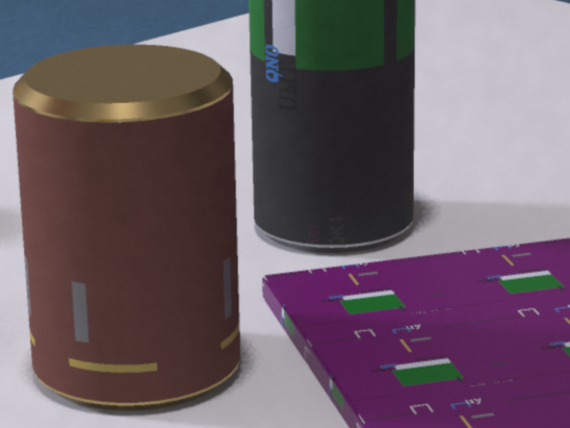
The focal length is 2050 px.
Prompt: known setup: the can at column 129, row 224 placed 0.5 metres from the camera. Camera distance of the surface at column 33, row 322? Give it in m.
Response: 0.527 metres

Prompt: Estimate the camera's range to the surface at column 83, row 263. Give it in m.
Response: 0.506 metres

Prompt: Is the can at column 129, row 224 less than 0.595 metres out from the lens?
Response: Yes

